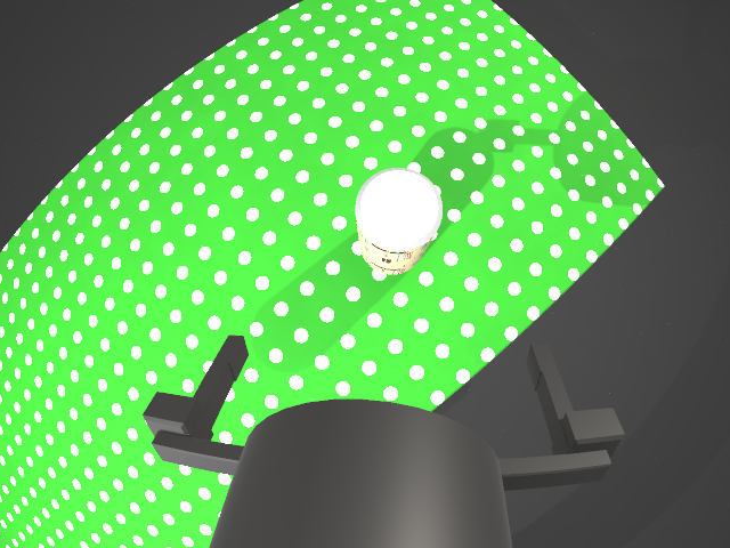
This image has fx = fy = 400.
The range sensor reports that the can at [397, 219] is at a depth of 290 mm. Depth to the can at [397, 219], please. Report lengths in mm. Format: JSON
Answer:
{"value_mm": 290}
